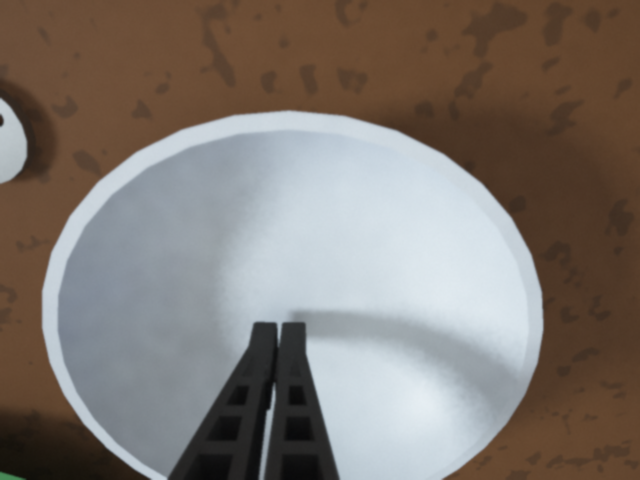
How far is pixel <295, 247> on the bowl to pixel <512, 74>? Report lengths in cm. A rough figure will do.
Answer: ~6 cm
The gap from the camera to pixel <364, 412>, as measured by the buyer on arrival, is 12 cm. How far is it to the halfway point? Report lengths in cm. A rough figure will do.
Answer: 6 cm
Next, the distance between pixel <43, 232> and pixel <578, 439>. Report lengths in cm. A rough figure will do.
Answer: ~17 cm
